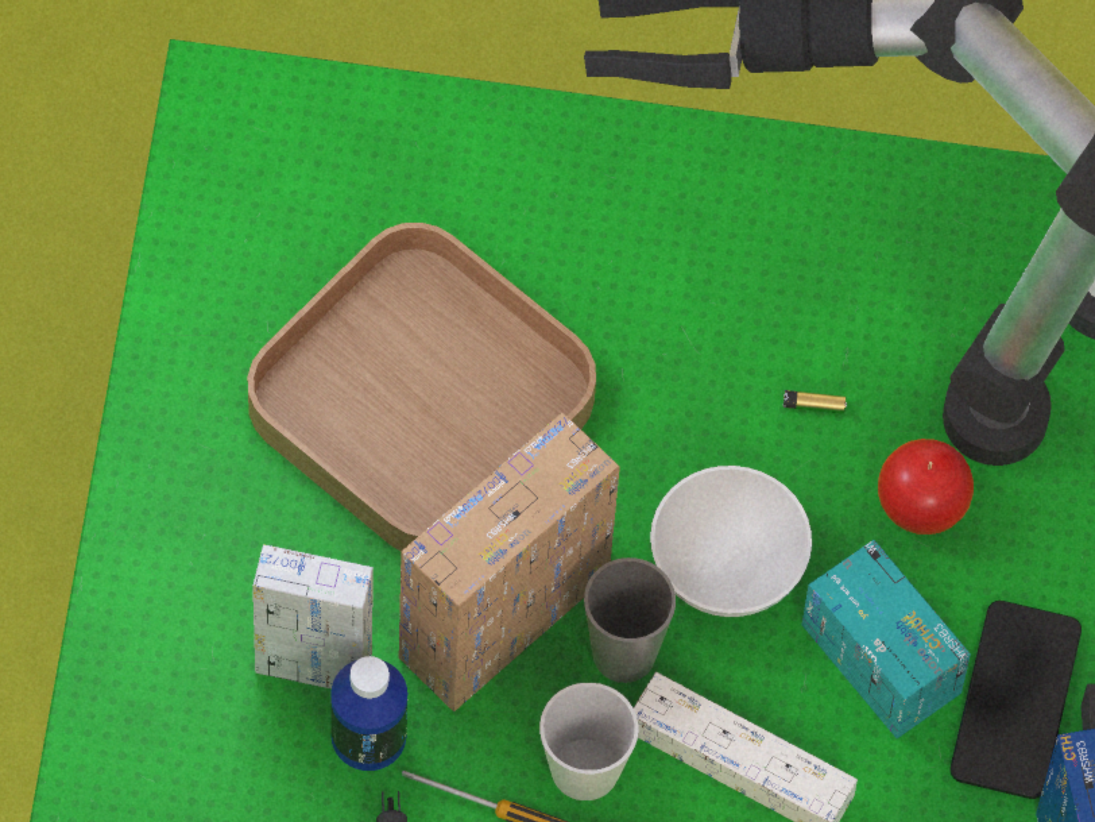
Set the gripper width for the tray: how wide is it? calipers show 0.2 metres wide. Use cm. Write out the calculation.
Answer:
True span = 20.0 cm (your figure)
There's nothing to calculate: the width is 20.0 cm.
